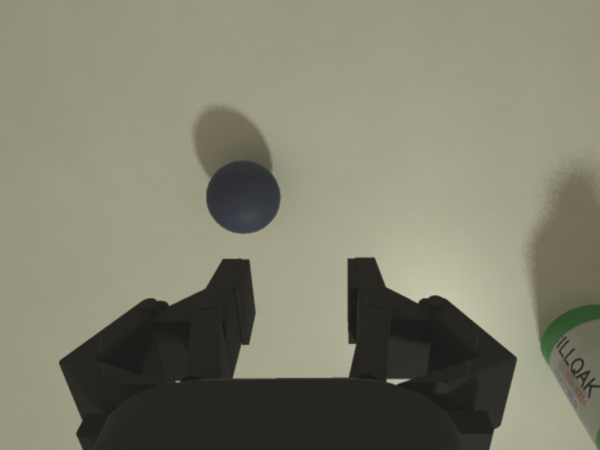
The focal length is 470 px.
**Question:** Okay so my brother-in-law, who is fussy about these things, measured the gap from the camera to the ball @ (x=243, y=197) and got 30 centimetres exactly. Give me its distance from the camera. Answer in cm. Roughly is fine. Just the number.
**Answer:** 30

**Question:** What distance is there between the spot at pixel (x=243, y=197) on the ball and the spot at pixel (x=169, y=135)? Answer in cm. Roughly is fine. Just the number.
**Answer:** 8

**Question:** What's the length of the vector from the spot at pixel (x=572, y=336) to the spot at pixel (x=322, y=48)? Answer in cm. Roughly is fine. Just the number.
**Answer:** 29

